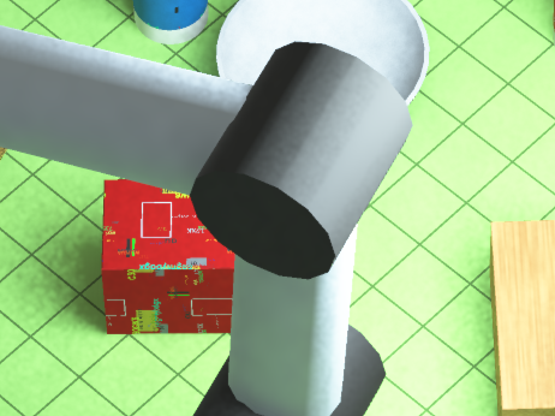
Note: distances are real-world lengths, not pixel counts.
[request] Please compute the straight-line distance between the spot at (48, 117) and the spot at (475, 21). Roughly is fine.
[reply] 2 feet.
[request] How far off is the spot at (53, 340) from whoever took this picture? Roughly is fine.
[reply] 10 feet.
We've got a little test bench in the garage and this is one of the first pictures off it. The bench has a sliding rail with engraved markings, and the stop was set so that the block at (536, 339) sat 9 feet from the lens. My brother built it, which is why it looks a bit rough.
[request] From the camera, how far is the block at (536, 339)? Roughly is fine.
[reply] 9 feet.
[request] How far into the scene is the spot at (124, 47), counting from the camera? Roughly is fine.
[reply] 10 feet.
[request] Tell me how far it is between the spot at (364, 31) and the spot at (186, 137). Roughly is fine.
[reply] 2 feet.
